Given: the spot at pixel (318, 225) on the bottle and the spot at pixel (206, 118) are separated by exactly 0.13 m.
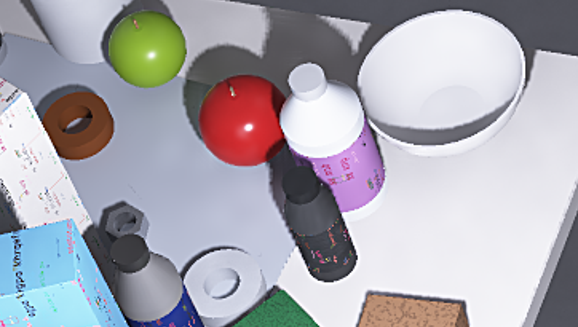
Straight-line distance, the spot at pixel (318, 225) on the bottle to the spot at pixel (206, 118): 0.13 m.
